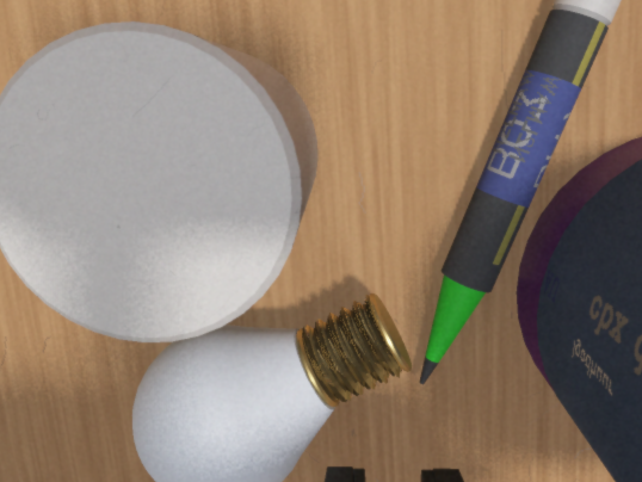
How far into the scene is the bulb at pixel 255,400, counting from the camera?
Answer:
~4.3 inches
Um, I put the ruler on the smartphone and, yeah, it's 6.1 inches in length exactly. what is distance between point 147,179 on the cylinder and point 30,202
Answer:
~0.6 inches
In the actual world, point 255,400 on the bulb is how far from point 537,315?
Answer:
~2.2 inches
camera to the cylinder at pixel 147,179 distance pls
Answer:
~3.1 inches
